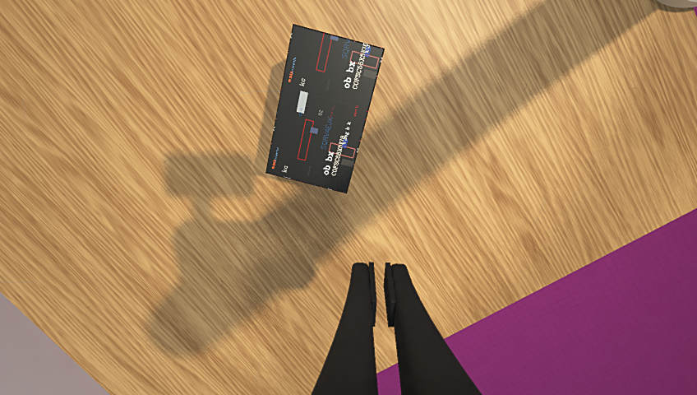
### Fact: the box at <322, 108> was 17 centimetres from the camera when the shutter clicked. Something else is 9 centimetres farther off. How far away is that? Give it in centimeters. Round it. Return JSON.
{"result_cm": 26}

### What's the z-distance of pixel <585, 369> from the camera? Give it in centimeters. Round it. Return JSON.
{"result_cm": 102}

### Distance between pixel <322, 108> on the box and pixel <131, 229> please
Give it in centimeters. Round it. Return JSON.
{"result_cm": 20}

